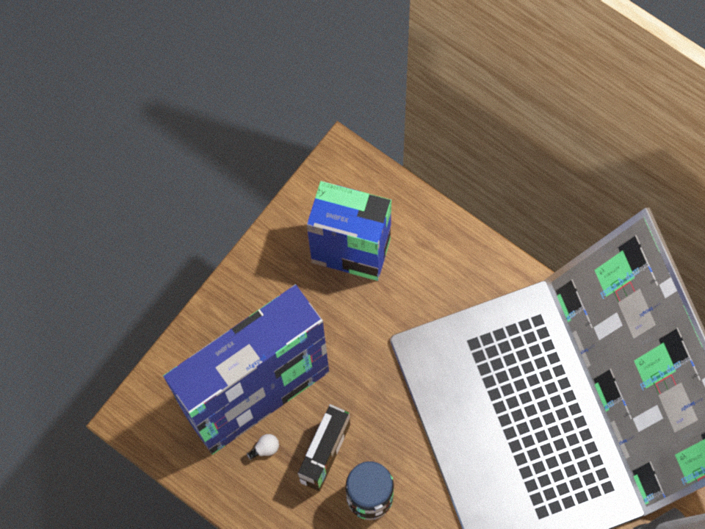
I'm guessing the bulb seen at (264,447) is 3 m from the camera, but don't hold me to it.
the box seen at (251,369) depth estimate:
1.8 m
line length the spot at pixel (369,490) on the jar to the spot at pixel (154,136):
1.2 m
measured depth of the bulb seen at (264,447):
2 m
